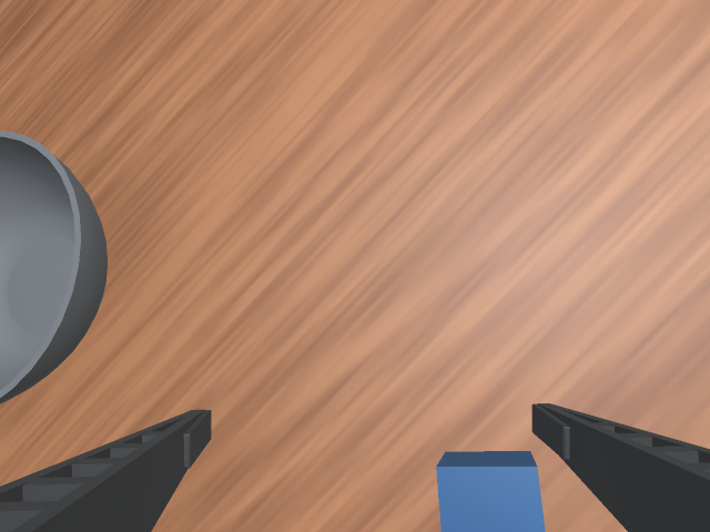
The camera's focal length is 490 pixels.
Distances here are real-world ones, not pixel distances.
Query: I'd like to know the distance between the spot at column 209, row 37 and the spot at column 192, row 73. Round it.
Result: Approximately 0.02 m.
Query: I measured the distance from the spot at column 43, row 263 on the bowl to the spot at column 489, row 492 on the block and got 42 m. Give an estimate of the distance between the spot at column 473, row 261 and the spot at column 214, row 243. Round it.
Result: Approximately 0.12 m.
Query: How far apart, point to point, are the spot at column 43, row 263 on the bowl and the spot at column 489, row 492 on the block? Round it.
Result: Roughly 0.25 m. The 42 m figure must have the wrong number or unit.
